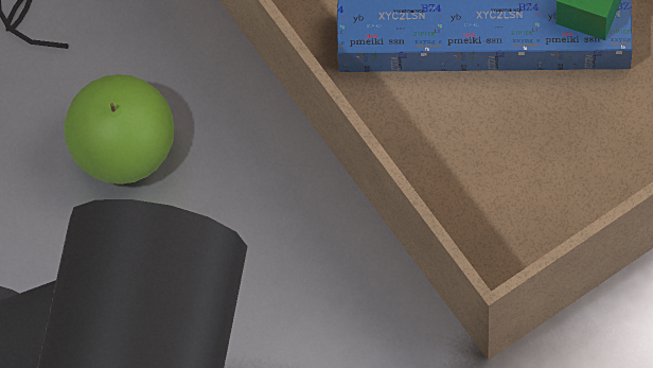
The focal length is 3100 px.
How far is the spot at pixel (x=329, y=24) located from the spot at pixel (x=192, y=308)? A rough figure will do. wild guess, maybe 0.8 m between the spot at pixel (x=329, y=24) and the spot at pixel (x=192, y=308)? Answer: The distance is about 0.7 m.
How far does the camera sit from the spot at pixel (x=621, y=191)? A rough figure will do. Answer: 2.2 m, roughly.
